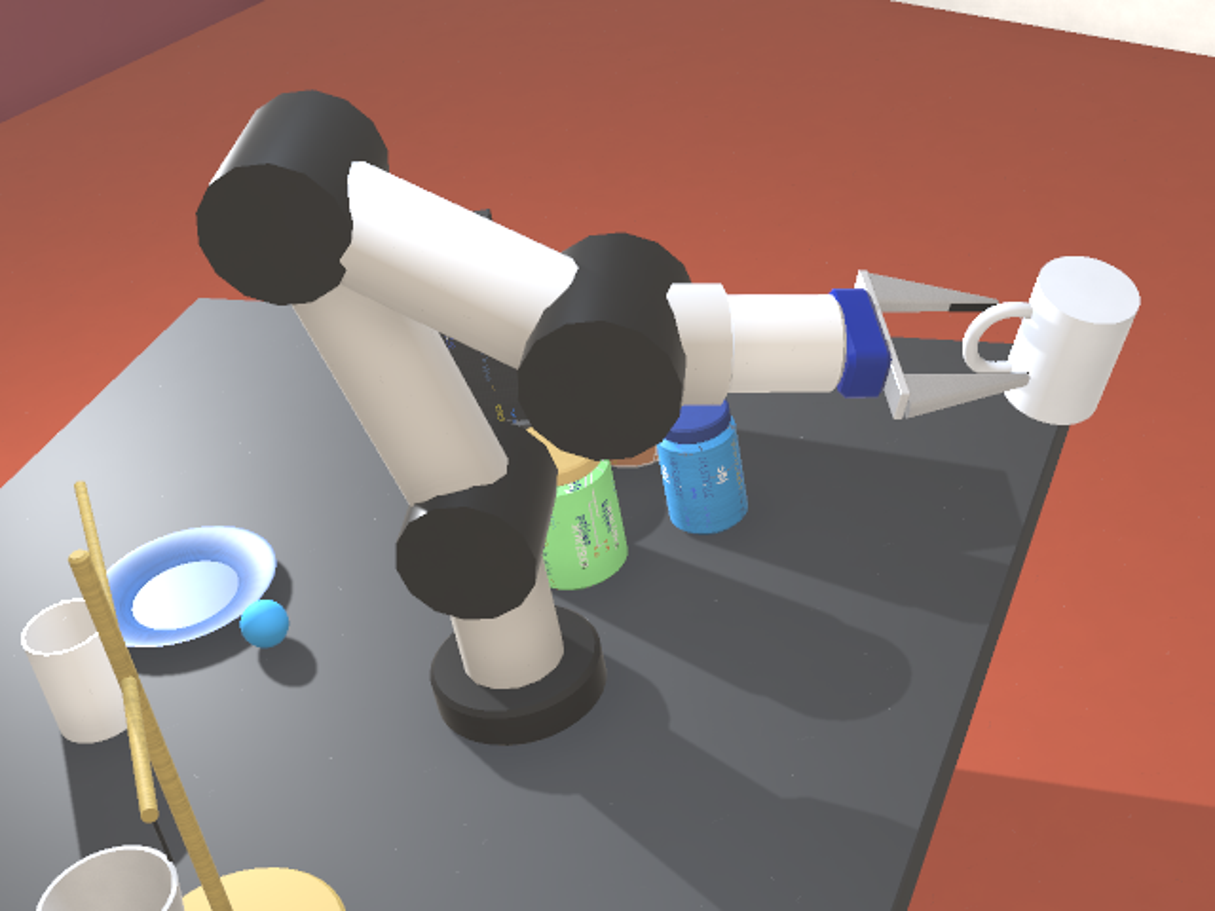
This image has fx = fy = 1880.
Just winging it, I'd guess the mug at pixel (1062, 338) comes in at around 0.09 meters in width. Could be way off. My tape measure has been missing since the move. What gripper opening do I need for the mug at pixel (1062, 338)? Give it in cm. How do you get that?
Distance from the camera ≈ 121.6 cm
Endpoints: (991, 307), (1115, 360)
Size in the image = √((1115 - 991)² + (360 - 307)²) = 135 px
Real size = distance from the camera × size in the image / focal length = 121.6 × 135 / 1880 = 8.7 cm
